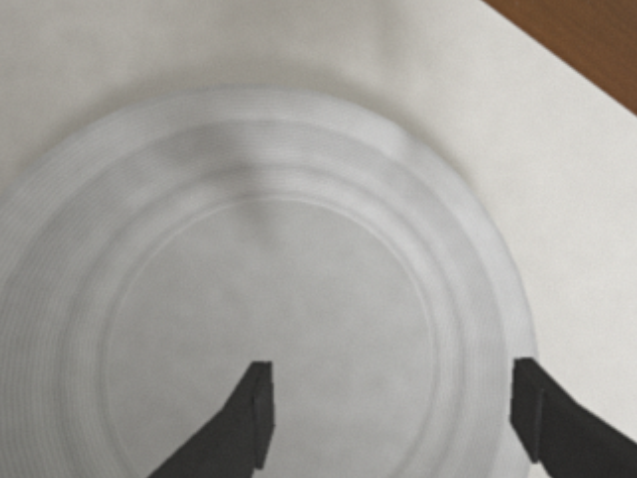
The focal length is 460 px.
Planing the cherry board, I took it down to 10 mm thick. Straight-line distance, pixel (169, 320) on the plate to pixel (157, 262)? 23 mm.
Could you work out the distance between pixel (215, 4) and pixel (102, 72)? 65 mm.
